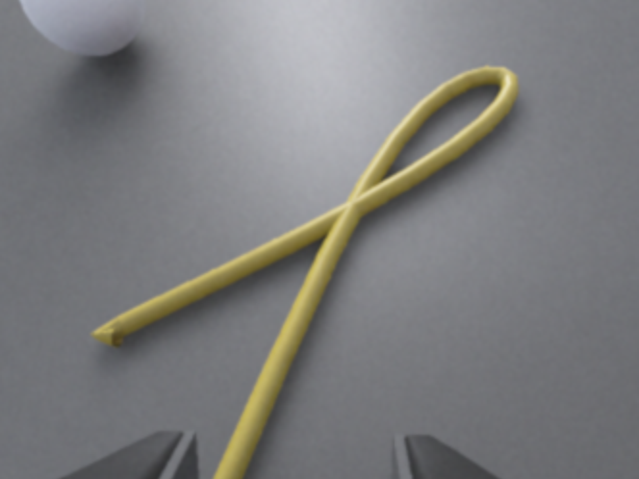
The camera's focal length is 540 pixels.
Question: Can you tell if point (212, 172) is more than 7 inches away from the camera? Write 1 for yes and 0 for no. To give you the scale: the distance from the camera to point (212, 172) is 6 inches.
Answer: 0

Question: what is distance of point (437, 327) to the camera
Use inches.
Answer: 4 inches

